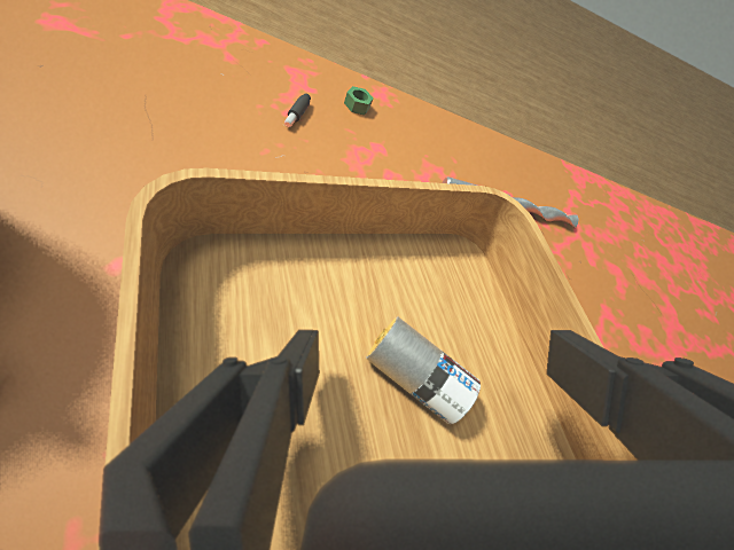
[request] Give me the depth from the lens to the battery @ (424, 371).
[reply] 6.3 inches
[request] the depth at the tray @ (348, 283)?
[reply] 7.8 inches
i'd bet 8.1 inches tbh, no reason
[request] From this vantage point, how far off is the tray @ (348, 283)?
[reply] 7.8 inches
